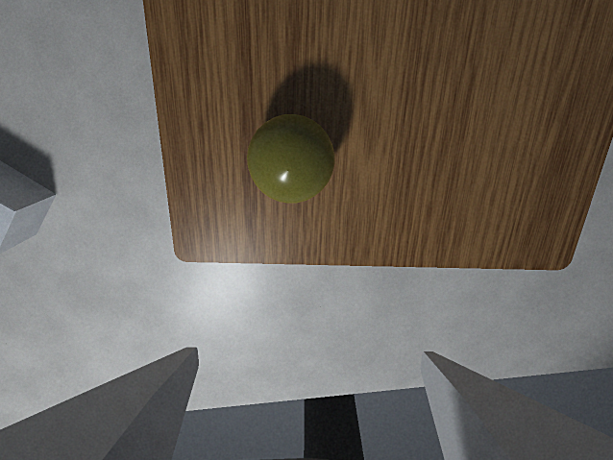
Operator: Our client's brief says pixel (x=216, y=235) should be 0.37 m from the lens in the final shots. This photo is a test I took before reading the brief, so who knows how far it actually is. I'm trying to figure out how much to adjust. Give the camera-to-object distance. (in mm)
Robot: I'd estimate 309 mm.
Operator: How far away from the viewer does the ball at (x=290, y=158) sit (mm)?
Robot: 220 mm.
